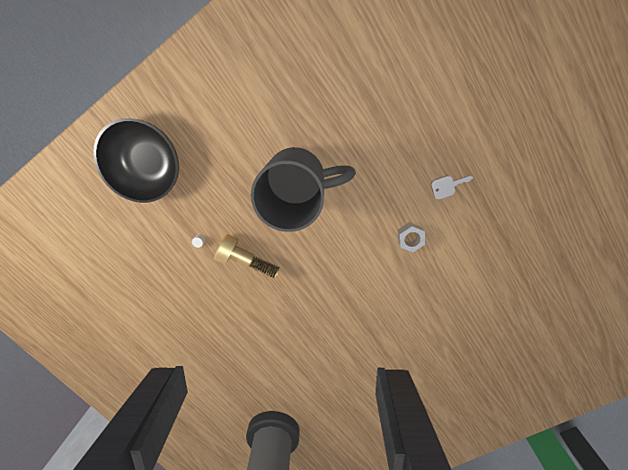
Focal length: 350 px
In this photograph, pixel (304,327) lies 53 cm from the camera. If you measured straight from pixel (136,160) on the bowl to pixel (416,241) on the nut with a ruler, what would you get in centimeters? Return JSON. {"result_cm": 37.5}
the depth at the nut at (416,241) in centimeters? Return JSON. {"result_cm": 46.5}
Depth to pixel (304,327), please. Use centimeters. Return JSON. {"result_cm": 53}
